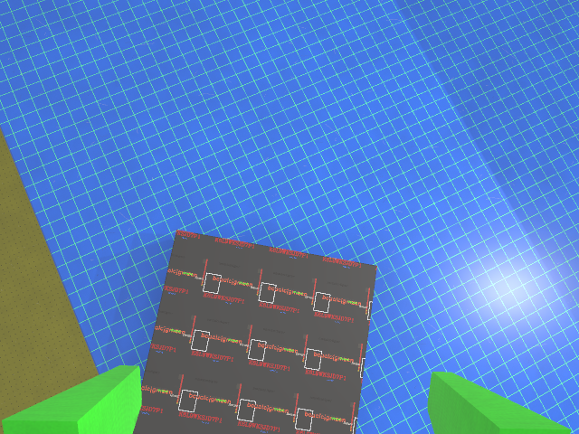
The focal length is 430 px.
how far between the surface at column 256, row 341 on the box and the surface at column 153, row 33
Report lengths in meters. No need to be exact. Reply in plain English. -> About 0.37 meters.
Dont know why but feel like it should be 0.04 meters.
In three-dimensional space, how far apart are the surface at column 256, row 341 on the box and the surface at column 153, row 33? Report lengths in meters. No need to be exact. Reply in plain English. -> It's about 0.37 meters.
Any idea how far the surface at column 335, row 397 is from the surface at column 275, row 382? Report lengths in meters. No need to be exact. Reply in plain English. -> I'd say 0.06 meters.
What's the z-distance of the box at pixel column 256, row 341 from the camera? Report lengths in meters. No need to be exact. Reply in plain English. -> About 0.41 meters.
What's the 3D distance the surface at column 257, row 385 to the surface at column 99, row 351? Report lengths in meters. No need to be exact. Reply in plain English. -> Close to 0.17 meters.
